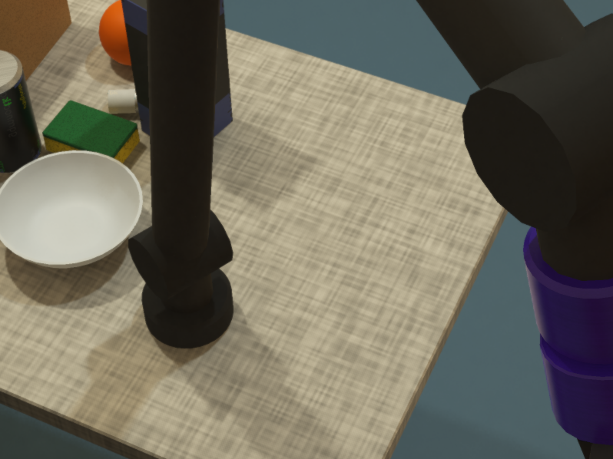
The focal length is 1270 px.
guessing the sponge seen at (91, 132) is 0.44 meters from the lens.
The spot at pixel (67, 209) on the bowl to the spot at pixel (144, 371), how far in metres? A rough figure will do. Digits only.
0.21
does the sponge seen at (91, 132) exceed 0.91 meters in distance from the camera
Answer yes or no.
Yes
